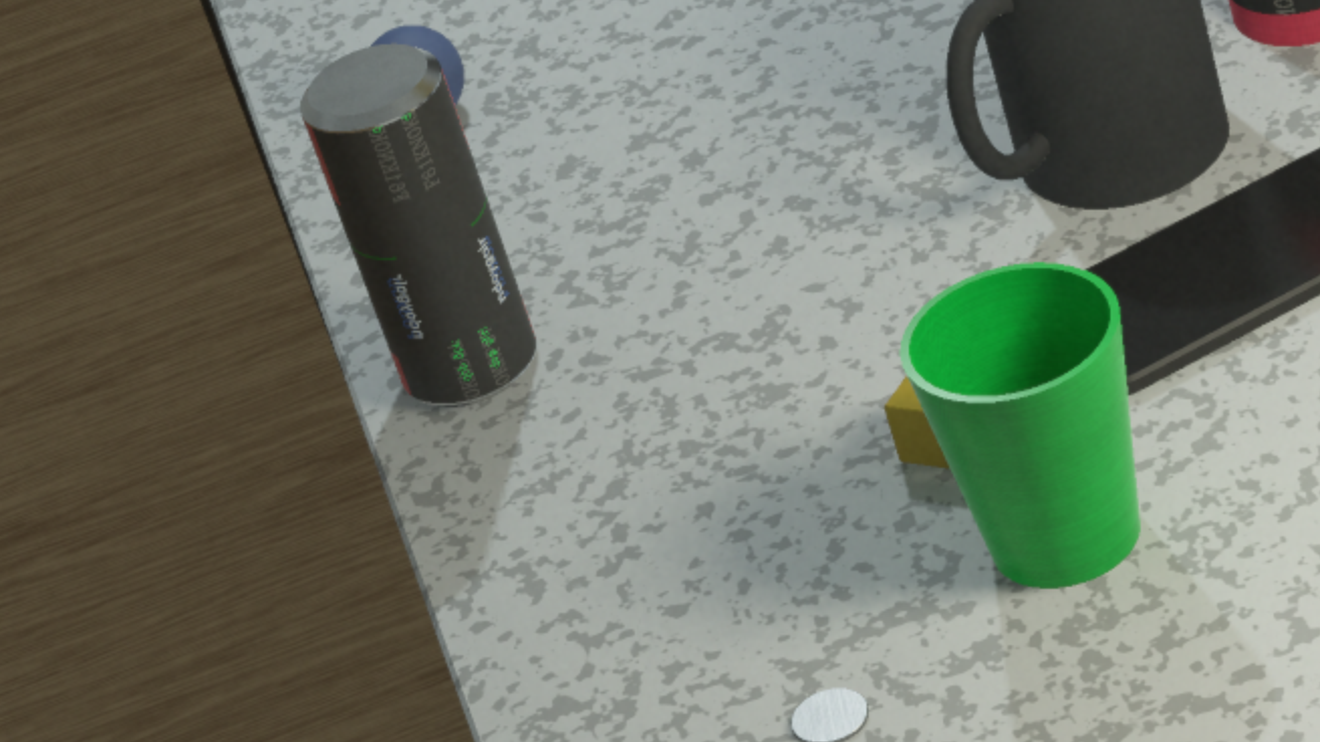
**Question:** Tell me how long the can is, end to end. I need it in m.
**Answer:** ~0.14 m

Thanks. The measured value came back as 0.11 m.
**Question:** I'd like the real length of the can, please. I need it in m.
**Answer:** 0.11 m

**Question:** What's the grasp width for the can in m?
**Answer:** ~0.04 m

